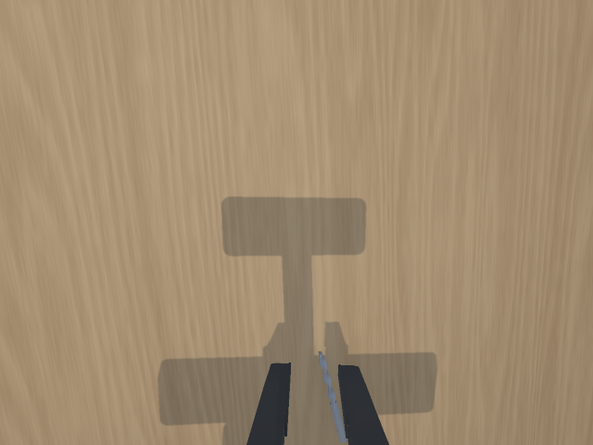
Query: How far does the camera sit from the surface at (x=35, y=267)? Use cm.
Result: 18 centimetres
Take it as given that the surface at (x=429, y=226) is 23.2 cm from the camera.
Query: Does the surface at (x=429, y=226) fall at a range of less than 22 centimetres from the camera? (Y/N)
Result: N
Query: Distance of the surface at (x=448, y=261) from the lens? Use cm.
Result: 23.9 centimetres
